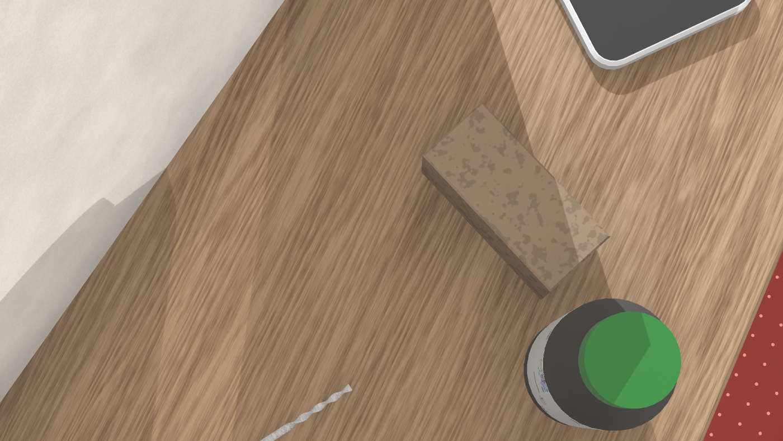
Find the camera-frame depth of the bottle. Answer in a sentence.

It's about 13.9 in away.

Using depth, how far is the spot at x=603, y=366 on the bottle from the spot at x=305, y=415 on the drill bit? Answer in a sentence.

My estimate is 6.1 in.

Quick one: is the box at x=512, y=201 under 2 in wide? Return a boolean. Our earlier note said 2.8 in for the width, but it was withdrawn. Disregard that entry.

true

